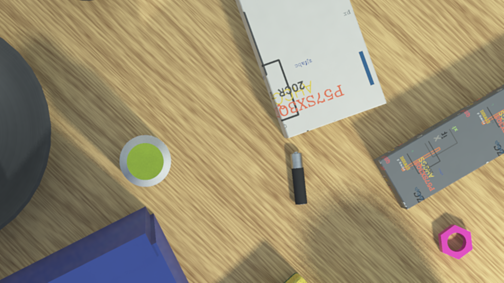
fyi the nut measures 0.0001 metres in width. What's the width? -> About 0.03 metres, going by the photo. Is 0.0001 metres a typo?
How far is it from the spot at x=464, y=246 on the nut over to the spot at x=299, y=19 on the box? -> 0.24 metres
